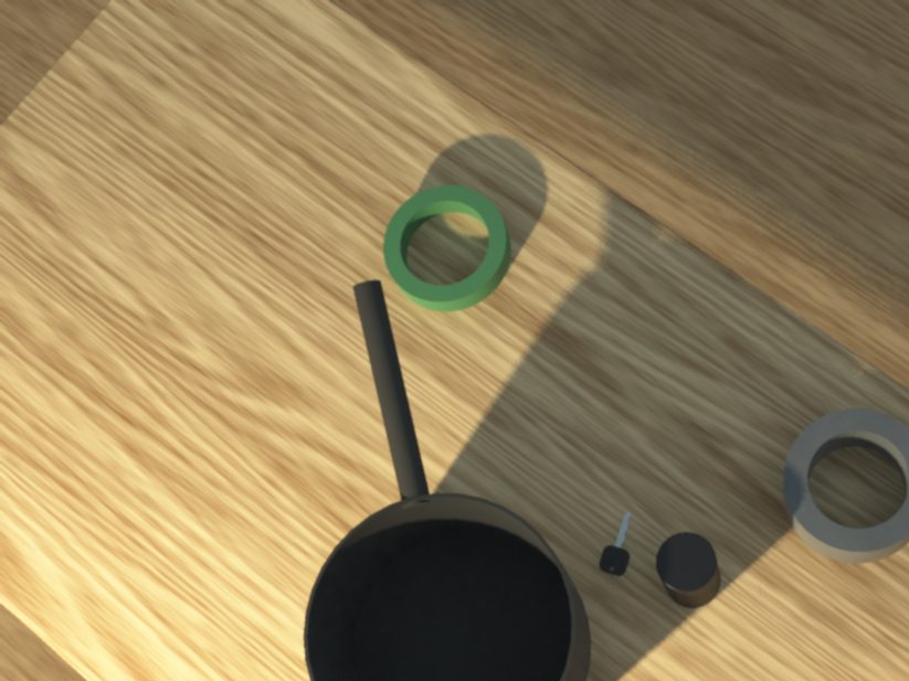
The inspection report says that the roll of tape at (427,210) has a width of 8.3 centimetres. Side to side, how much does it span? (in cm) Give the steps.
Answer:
Physical size ≈ 8.3 cm (as stated)
There's nothing to calculate: the width is 8.3 cm.
